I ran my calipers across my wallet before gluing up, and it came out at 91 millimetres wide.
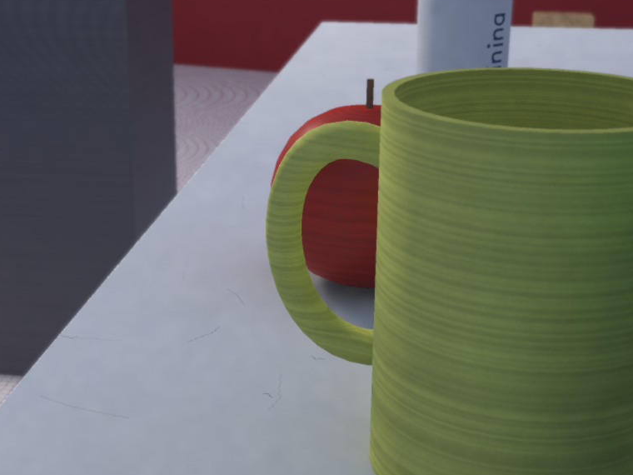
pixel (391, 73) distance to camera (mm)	810
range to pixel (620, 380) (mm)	248
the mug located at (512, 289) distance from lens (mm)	238
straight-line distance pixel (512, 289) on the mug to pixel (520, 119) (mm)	73
